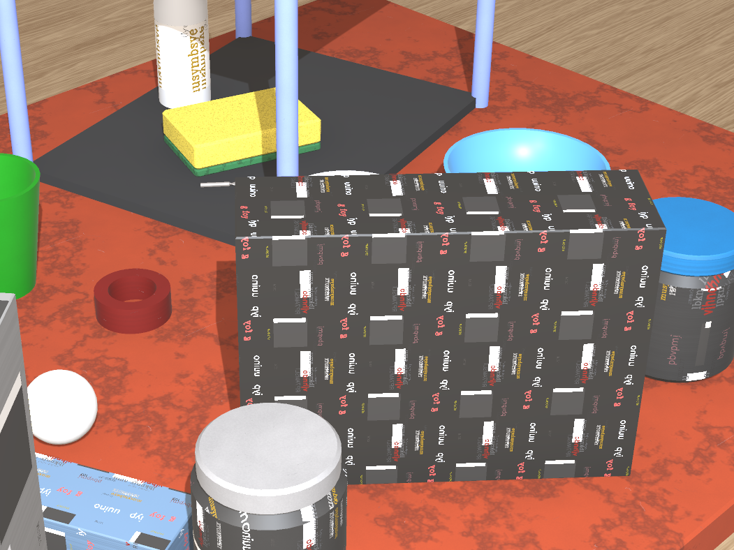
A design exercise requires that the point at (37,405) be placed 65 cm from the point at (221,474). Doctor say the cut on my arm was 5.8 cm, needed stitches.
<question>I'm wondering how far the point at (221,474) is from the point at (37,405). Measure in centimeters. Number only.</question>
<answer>20.4</answer>
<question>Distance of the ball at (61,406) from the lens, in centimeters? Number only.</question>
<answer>85.3</answer>
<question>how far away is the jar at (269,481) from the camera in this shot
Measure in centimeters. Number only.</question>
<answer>68.7</answer>
